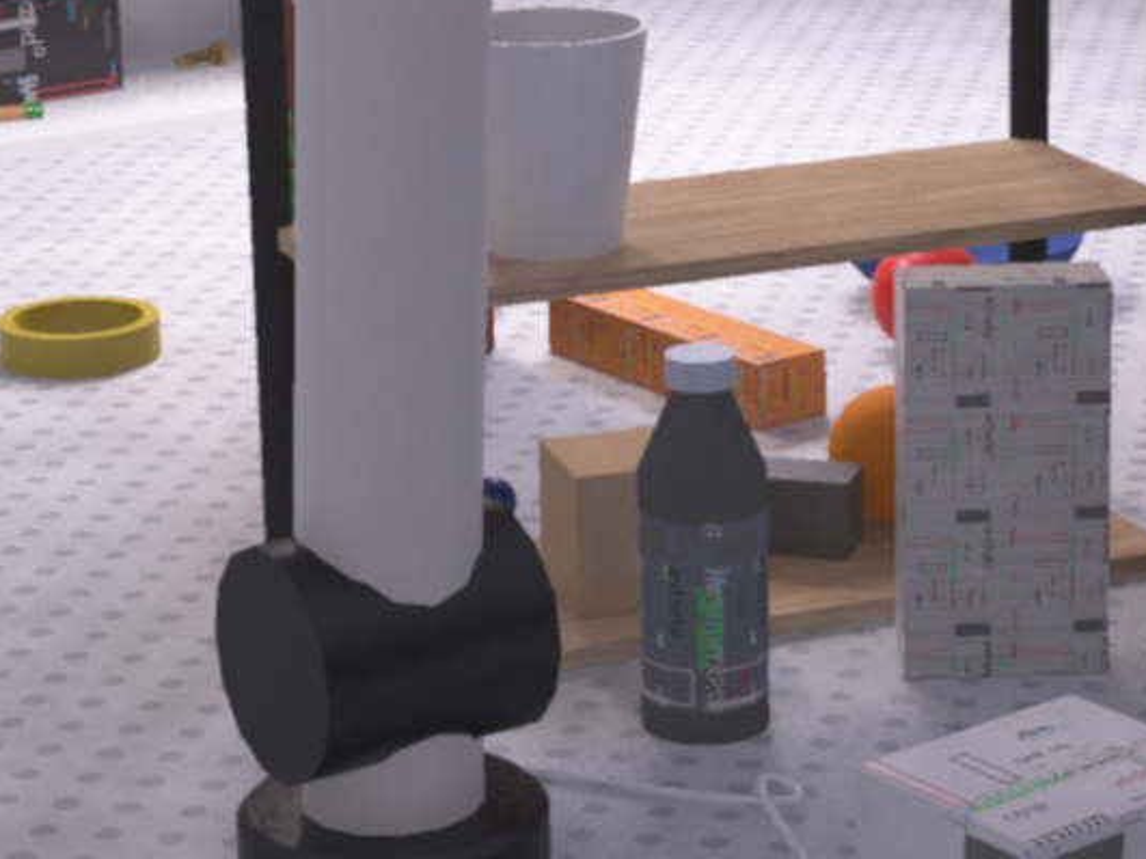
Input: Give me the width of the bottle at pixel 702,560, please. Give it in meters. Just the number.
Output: 0.05
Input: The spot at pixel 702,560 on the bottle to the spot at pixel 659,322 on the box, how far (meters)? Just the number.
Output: 0.53
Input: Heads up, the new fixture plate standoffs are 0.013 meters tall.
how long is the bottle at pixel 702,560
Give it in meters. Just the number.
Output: 0.17
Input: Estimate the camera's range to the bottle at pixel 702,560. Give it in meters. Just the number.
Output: 1.53
